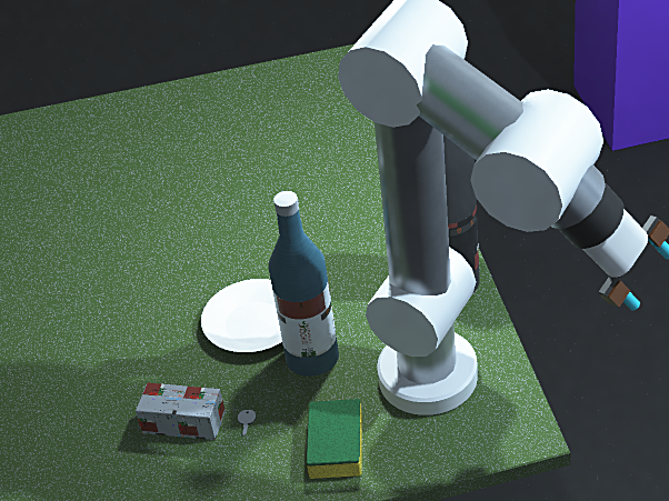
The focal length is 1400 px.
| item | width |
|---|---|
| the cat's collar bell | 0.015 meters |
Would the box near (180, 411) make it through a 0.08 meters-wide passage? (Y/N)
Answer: Y.
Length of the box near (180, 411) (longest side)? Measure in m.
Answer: Roughly 0.12 meters.
